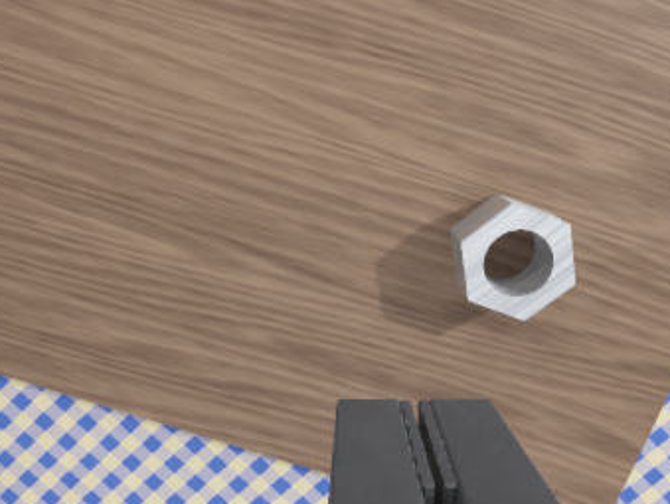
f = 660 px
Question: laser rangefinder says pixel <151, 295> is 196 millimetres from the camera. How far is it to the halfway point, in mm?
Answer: That would be 98 millimetres.

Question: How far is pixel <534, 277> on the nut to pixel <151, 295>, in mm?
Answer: Straight line: 111 millimetres.

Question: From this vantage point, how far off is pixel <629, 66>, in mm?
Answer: Depth: 183 millimetres.

